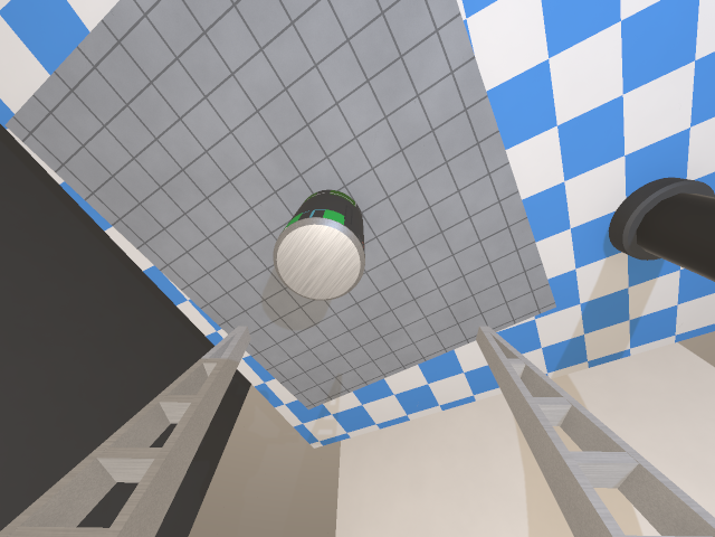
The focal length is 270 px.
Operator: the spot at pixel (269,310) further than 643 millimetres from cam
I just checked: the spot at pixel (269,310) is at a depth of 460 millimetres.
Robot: No.
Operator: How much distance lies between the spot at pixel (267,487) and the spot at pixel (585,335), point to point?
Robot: 3116 millimetres.
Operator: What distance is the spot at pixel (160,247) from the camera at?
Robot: 407 millimetres.
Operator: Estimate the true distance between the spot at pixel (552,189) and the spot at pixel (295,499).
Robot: 3431 millimetres.
